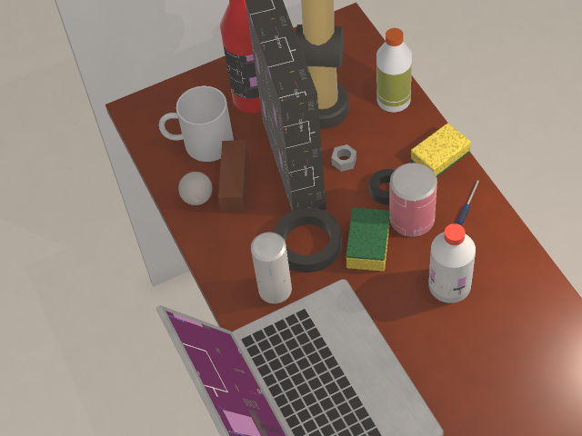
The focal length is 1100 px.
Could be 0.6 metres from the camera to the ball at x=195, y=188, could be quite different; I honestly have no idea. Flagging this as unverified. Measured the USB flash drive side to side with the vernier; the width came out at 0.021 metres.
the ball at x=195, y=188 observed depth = 1.8 metres
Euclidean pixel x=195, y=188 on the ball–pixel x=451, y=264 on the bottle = 0.5 metres
